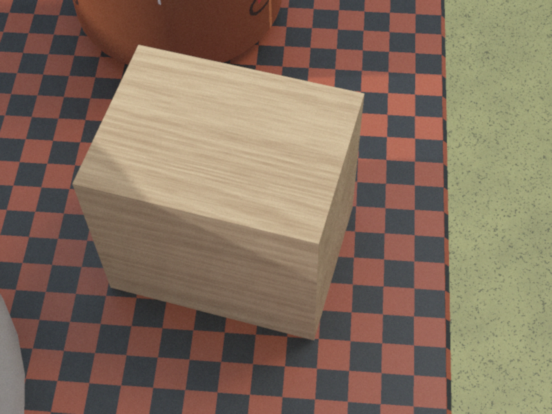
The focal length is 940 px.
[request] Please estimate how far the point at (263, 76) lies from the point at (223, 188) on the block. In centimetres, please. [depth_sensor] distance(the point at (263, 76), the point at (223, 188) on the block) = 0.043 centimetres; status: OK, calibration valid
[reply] Roughly 4.2 centimetres. The 0.043 centimetres figure must have the wrong number or unit.
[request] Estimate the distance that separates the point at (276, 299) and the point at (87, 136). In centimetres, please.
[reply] 10.9 centimetres
